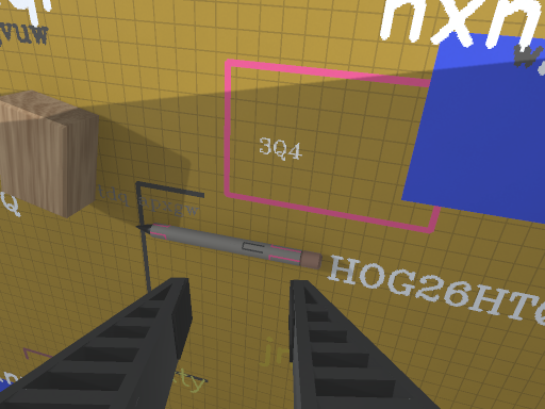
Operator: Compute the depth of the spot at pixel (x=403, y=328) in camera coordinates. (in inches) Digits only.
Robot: 7
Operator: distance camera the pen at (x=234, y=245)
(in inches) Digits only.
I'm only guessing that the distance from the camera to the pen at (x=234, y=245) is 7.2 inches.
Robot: 6.8
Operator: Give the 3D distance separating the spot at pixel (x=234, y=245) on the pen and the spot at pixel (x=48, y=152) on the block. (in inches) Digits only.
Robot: 3.5
